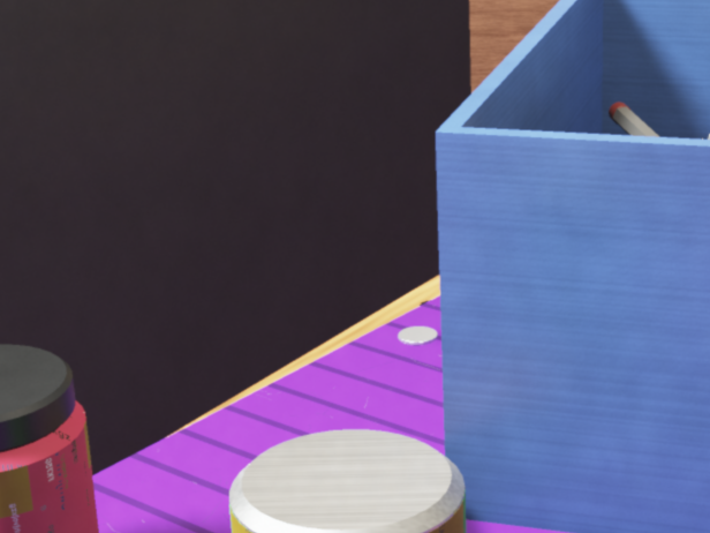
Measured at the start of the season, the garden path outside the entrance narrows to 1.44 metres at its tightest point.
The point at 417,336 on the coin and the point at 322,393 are 0.08 metres apart.
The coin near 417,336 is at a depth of 0.91 metres.
